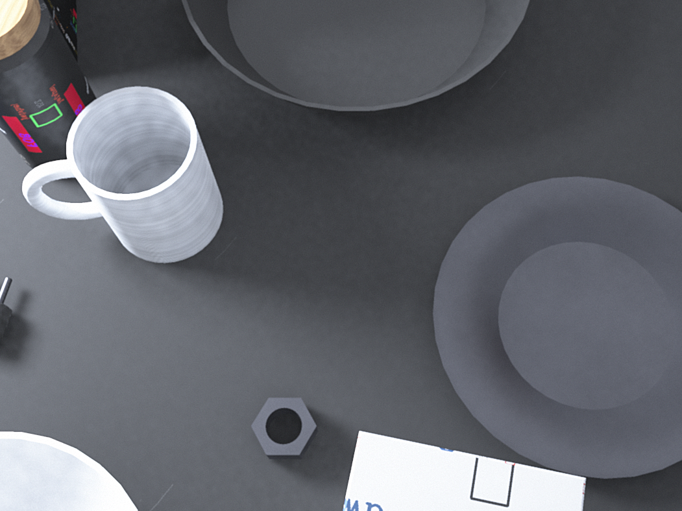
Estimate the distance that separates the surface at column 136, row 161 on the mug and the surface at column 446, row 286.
about 21.3 centimetres
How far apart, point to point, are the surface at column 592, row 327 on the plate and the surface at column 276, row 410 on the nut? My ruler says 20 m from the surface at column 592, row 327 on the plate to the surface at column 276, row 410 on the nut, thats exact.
About 19.6 centimetres, going by the photo. Is 20 m a typo?
